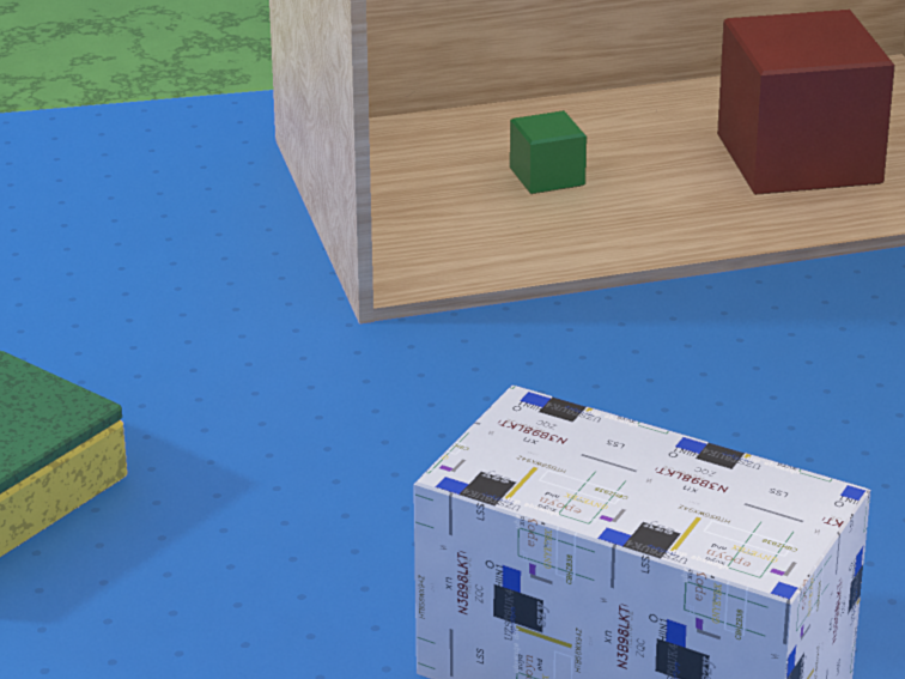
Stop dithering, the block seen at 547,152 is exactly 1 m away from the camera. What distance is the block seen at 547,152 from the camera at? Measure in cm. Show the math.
Distance from the camera = 100.0 cm (your figure)
No estimate is needed, so the answer is 100.0 cm.
